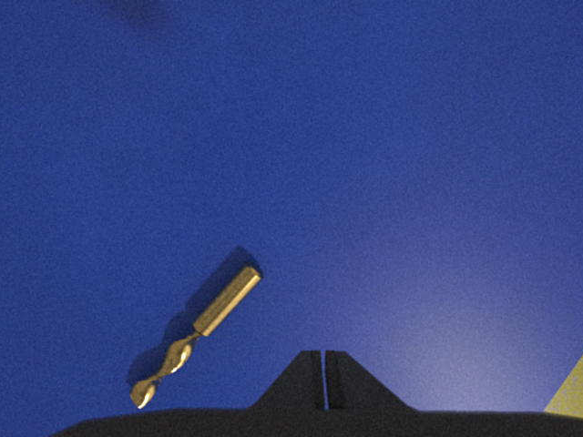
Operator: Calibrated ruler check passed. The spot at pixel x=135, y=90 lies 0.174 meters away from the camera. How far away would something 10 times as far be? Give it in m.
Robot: 1.74
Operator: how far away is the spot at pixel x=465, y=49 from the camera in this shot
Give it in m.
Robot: 0.174
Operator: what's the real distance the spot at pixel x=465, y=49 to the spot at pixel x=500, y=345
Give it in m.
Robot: 0.112
